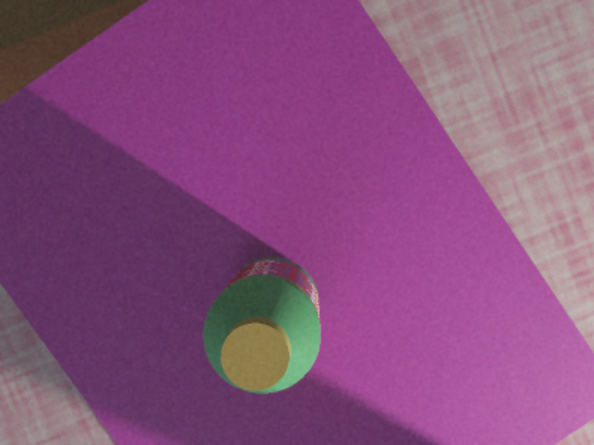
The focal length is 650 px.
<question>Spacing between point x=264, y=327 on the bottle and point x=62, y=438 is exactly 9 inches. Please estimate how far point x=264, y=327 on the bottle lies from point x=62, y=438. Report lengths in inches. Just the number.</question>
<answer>9</answer>
